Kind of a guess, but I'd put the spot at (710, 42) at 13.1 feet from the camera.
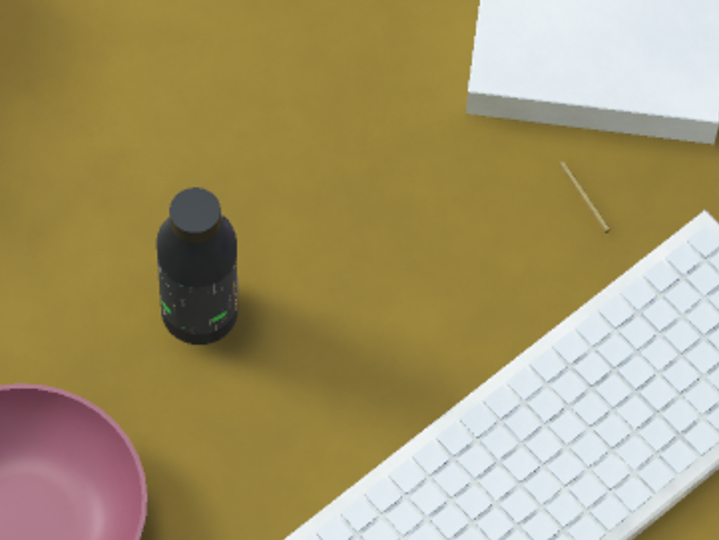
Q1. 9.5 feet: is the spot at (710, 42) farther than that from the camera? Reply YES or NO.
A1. NO

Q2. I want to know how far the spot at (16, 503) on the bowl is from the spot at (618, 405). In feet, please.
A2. 1.2

